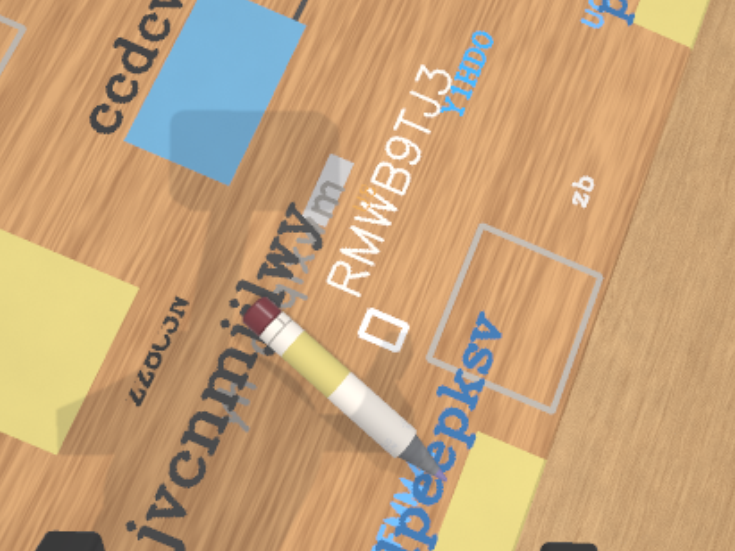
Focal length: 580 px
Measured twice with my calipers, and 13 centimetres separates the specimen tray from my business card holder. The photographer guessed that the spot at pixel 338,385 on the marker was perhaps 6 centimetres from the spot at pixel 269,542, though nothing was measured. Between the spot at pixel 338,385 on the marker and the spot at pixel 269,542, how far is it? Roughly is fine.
7 centimetres

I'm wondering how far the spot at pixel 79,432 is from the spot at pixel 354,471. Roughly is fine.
11 centimetres

